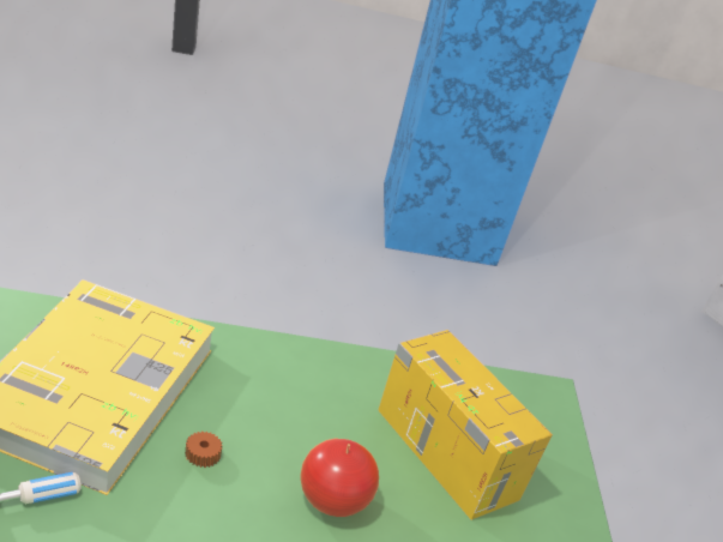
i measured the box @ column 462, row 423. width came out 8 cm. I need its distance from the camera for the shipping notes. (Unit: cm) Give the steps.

True size = 8.0 cm (given)
Edges: (420, 460), (498, 382)
Size in pixels = √((498 − 420)² + (460 − 382)²) = 110 px
Focal length ≈ 920 px
Distance = focal length × true size ÷ size in pixels = 920 × 8.0 ÷ 110 = 66.9 cm
